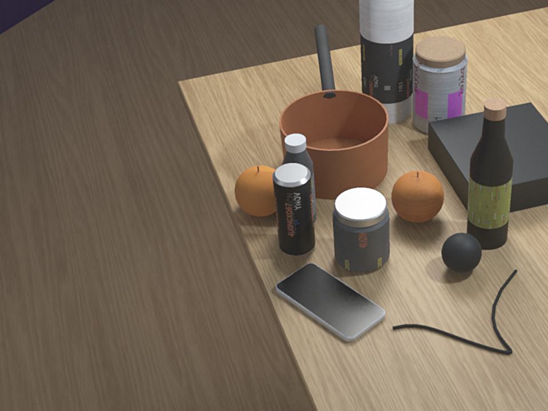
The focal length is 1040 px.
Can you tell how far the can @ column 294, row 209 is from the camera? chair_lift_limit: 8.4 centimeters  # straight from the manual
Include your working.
True size ≈ 5.2 cm
Endpoints: (276, 211), (313, 208)
Size in the image = √((313 - 276)² + (211 - 208)²) = 37 px
Depth = focal length · true size / size in the image = 1040 · 5.2 / 37 = 146.2 cm
